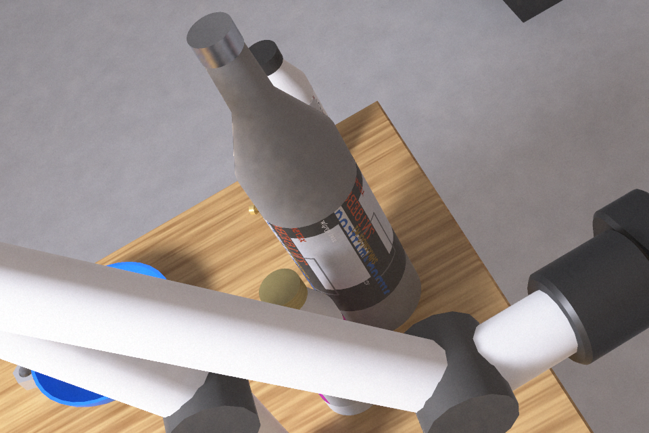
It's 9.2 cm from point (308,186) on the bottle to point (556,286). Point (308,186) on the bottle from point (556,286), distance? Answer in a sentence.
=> The 3D distance between point (308,186) on the bottle and point (556,286) comes to 9.2 cm.
